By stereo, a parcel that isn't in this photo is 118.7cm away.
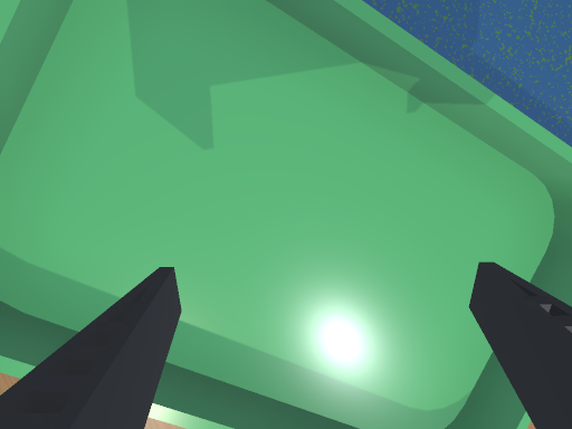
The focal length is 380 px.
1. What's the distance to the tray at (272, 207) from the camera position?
20cm
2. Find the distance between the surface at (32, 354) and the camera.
15.7cm
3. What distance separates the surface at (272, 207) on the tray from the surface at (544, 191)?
17.1cm
